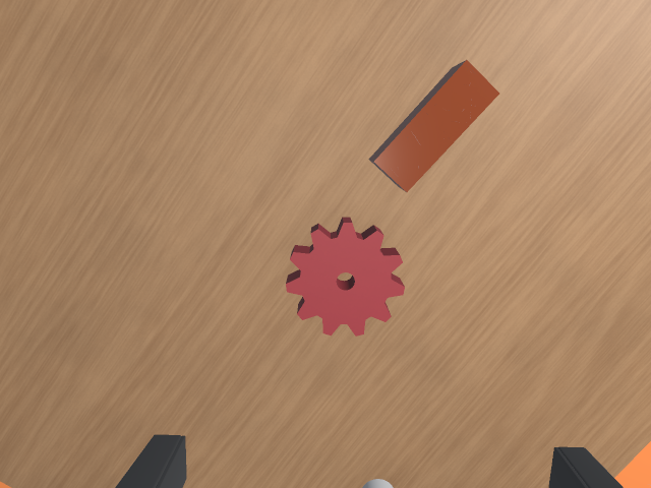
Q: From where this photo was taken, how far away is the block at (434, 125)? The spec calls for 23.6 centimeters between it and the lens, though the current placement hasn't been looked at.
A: 18.7 centimeters
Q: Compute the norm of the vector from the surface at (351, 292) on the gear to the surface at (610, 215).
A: 12.3 centimeters
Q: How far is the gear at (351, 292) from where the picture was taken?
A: 20.9 centimeters
